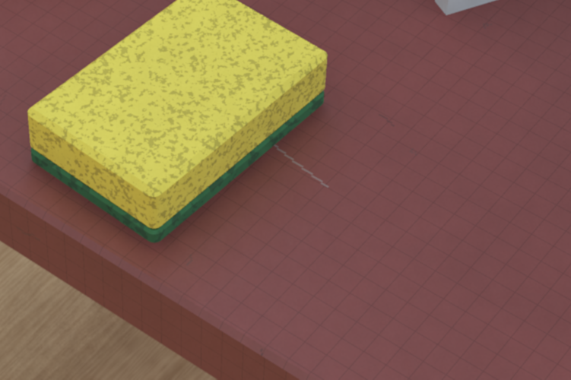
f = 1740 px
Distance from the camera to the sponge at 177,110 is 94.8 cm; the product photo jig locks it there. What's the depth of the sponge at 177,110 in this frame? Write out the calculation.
Distance ≈ 94.8 cm (from the question)
There's nothing to calculate: the depth is 94.8 cm.
